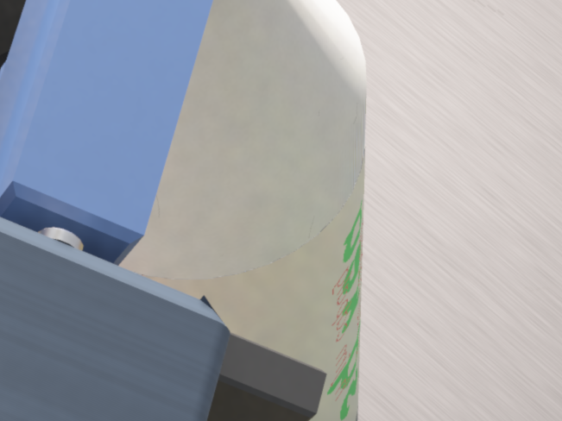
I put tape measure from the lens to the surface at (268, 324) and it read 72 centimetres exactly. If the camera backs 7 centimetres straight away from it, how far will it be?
79 centimetres
